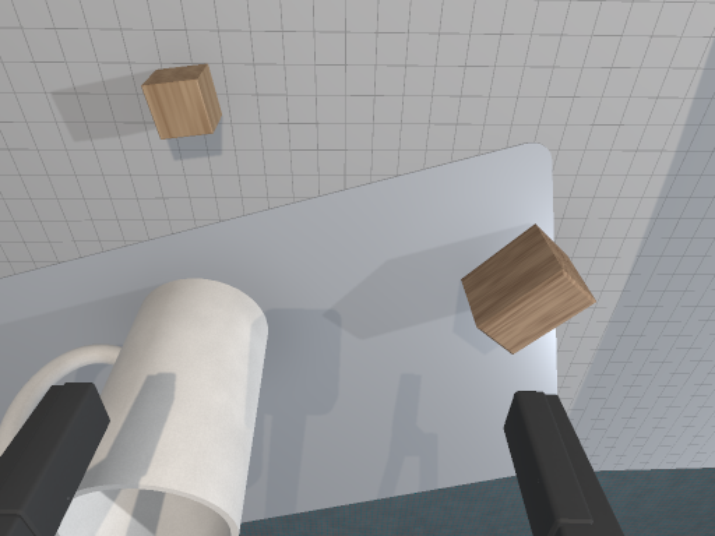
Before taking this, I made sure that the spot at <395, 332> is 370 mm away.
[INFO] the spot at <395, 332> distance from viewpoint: 370 mm
